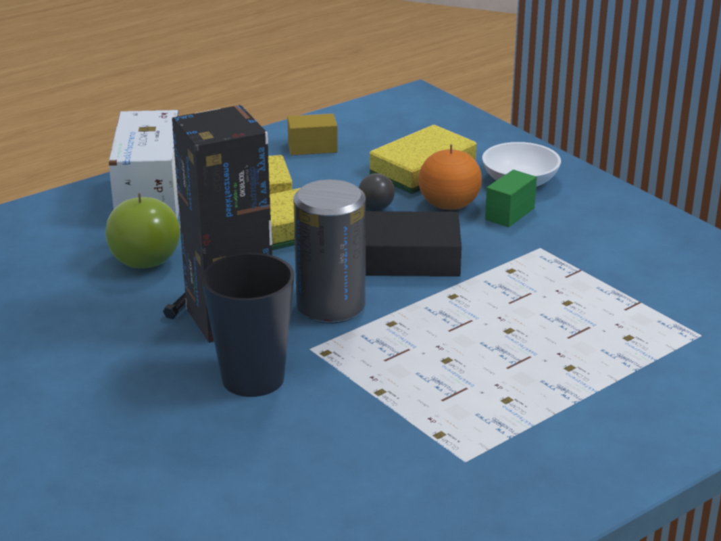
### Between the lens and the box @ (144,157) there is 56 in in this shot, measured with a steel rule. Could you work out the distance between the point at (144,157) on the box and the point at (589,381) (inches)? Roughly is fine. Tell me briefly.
21 in

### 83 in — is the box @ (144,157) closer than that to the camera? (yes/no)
yes

